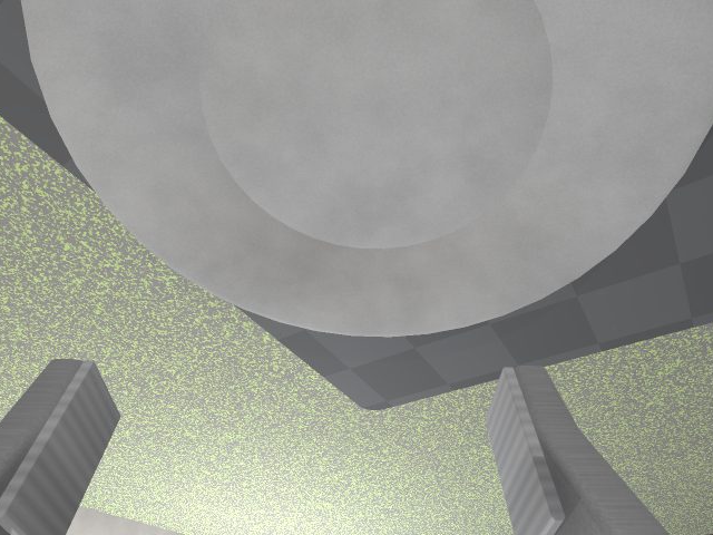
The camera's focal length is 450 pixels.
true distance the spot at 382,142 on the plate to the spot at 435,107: 2.6 cm
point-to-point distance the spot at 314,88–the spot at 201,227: 9.1 cm
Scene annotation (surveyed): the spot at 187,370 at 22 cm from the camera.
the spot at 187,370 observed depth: 22 cm
